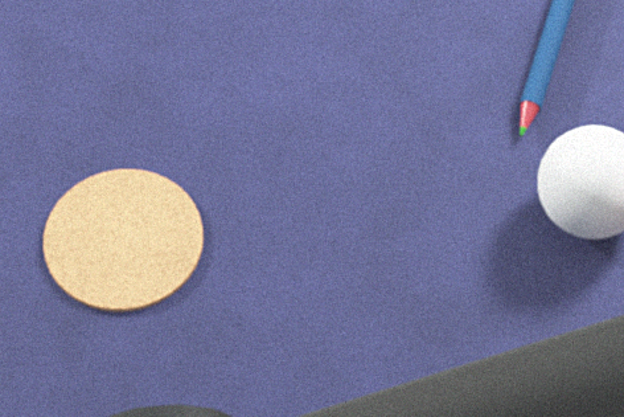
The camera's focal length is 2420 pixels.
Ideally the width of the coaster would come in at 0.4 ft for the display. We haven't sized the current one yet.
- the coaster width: 0.3 ft
